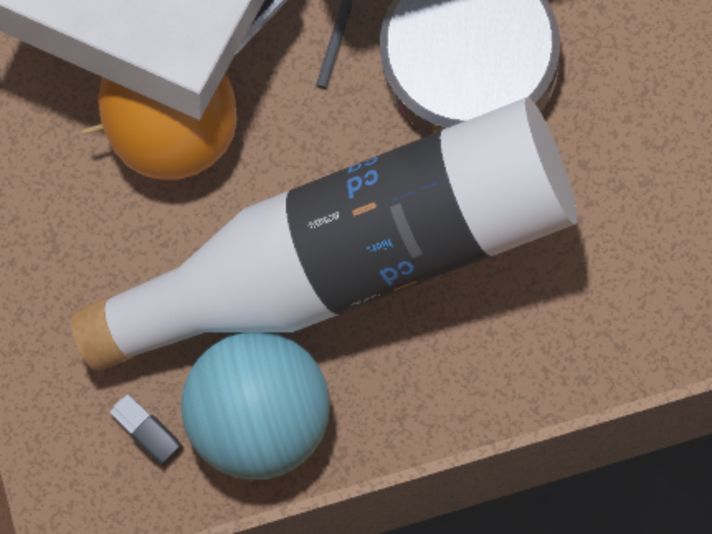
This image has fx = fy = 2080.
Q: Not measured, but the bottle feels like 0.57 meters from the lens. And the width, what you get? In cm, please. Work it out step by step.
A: Distance from the camera ≈ 91.9 cm
Edge pixels: (295, 189), (342, 311)
Apparent size = √((342 − 295)² + (311 − 189)²) = 131 px
Actual size = distance from the camera × apparent size ÷ focal length = 91.9 × 131 ÷ 2080 = 5.8 cm
